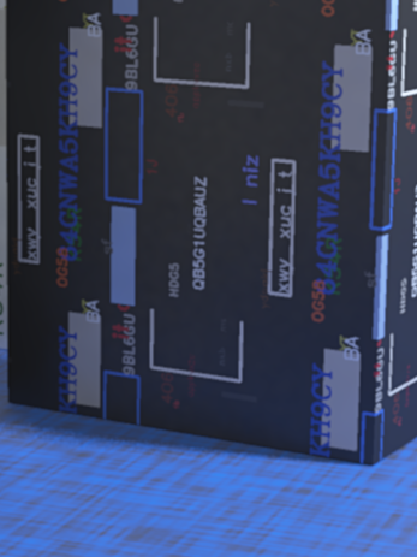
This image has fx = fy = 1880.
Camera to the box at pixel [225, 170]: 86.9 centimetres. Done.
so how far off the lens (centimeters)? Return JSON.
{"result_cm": 86.9}

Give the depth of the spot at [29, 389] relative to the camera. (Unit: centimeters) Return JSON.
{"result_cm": 94.4}

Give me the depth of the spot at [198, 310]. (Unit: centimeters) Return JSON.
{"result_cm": 88.9}

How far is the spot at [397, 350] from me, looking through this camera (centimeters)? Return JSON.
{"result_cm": 86.9}

